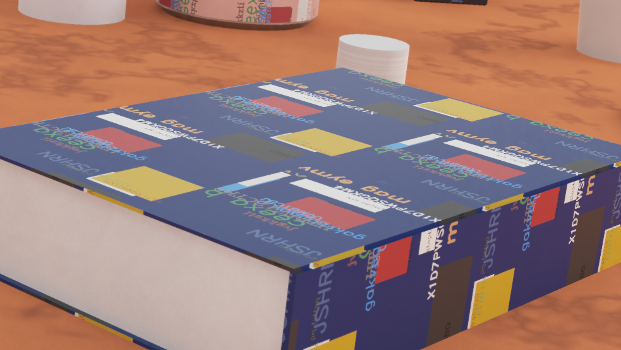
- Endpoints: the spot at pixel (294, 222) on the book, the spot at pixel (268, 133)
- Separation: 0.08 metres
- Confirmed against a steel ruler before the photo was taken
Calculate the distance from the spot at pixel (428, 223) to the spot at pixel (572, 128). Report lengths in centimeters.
Approx. 27.1cm
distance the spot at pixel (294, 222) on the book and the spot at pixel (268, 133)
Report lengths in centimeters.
8cm
